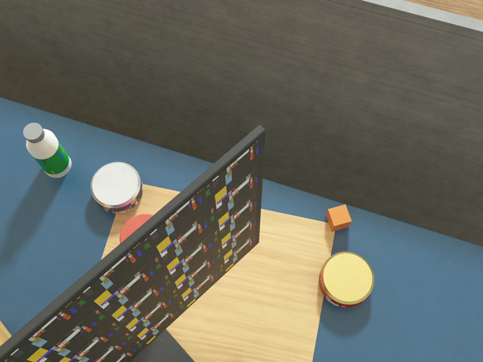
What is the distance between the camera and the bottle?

About 37.5 inches.

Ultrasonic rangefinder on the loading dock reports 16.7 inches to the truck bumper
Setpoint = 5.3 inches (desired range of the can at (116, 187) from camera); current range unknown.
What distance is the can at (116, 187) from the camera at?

Maybe 39.1 inches.

